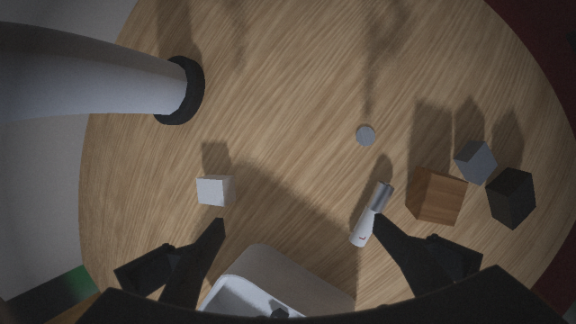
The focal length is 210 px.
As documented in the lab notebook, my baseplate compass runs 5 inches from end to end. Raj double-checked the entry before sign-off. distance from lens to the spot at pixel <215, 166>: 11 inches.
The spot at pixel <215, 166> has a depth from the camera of 11 inches.
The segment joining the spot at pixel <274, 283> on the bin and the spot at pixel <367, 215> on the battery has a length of 5 inches.
